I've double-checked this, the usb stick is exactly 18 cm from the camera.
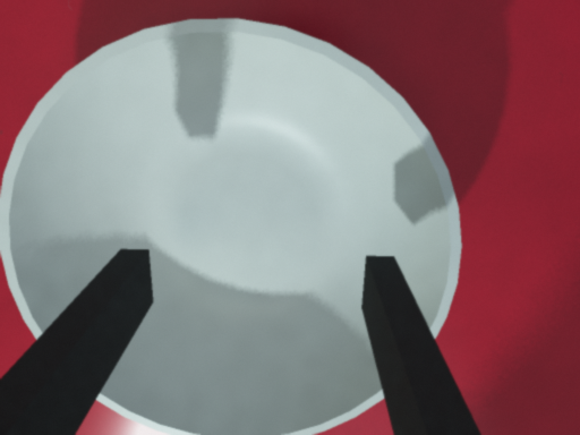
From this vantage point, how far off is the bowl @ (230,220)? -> 16.4 cm.
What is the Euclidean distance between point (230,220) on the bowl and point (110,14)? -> 7.7 cm.
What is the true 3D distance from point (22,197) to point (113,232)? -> 3.4 cm.
